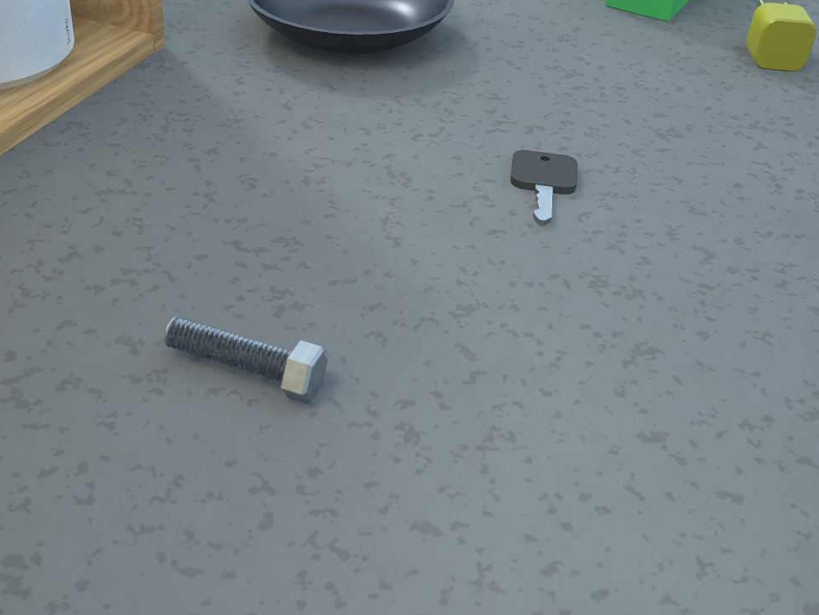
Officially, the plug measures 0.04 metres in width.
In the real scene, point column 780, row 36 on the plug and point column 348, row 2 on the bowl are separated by 0.29 metres, point to point.
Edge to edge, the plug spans 0.04 metres.
